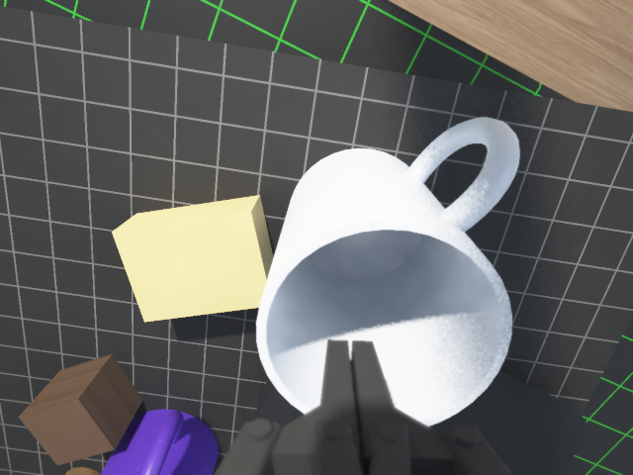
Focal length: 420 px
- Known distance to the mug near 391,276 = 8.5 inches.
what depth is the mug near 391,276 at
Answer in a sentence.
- The depth is 8.5 inches.
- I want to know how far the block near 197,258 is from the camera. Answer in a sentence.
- The depth is 7.7 inches.
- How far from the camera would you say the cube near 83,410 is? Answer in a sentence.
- The camera is 8.6 inches from the cube near 83,410.
